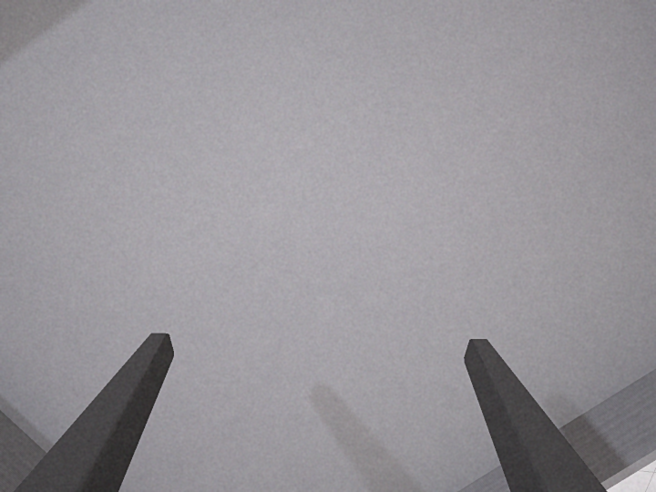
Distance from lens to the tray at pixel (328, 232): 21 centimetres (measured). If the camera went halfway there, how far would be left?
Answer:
That comes to 10.5 centimetres.
